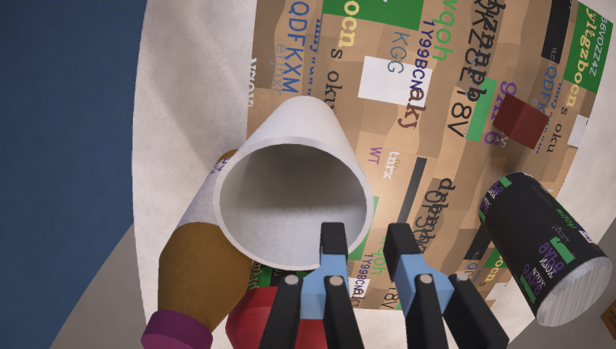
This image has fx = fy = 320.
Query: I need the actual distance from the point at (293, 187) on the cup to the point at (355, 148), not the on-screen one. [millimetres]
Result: 62
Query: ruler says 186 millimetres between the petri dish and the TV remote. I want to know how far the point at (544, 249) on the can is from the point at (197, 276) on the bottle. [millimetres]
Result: 207
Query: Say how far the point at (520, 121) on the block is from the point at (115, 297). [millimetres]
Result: 1730
